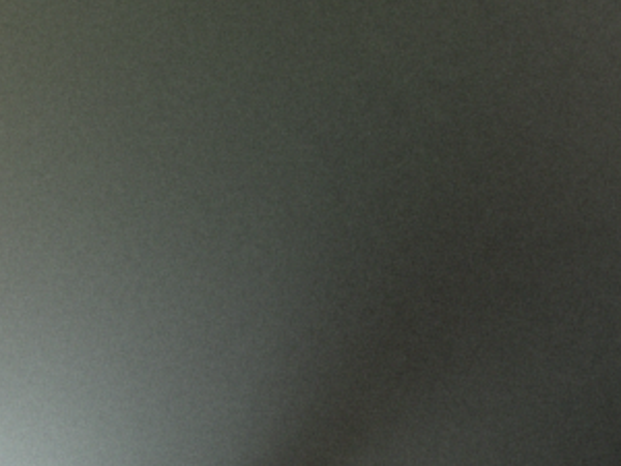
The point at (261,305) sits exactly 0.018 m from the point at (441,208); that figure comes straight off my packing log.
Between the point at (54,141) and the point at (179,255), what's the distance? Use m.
0.013 m

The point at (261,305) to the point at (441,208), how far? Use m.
0.018 m

